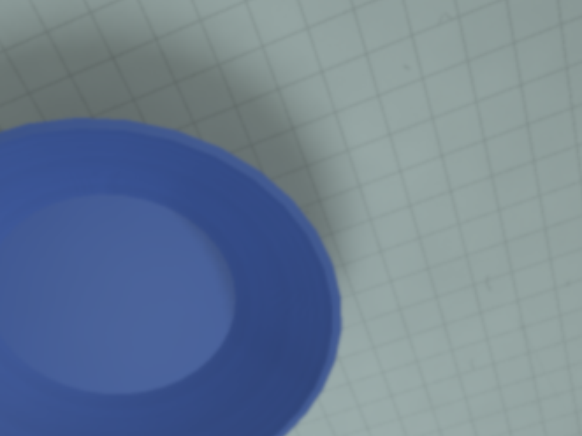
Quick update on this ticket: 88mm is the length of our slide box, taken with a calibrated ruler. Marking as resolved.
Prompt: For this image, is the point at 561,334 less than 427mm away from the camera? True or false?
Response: true

